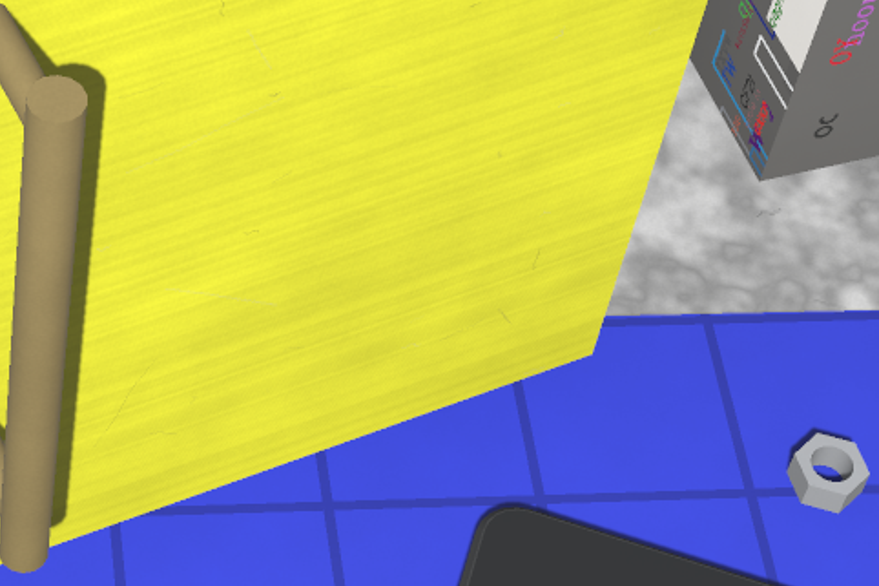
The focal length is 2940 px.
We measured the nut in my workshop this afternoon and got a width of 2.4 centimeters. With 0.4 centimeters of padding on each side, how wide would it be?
3.2 centimeters
